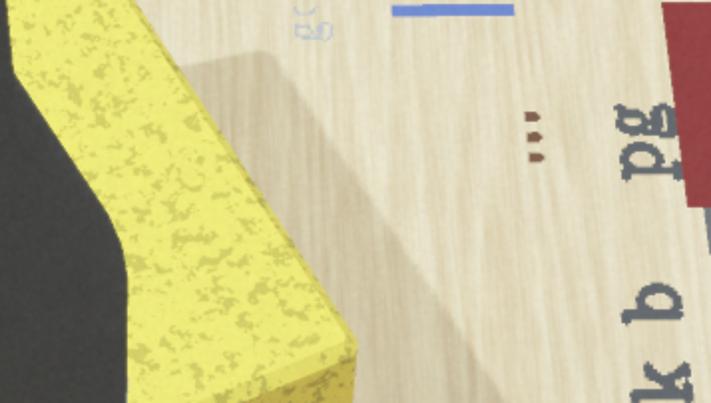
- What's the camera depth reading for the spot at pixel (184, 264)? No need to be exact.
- 26 in
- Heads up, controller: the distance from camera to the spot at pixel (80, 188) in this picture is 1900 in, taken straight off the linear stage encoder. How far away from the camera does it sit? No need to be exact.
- It looks closer to 21 in, so I'd double-check that 1900 in.
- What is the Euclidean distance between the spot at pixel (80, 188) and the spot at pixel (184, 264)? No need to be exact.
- 5 in
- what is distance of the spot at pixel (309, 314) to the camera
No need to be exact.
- 26 in
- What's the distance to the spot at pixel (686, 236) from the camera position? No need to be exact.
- 28 in
